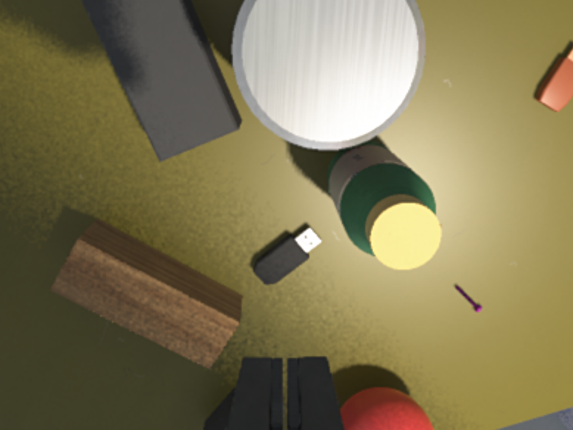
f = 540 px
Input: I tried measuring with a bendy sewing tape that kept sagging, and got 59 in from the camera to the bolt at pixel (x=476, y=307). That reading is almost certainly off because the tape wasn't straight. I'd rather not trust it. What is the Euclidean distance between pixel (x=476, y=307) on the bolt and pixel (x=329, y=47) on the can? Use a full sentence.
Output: The segment joining pixel (x=476, y=307) on the bolt and pixel (x=329, y=47) on the can has a length of 9 in.
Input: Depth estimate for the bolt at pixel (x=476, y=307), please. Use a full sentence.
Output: The depth of the bolt at pixel (x=476, y=307) is 14 in.
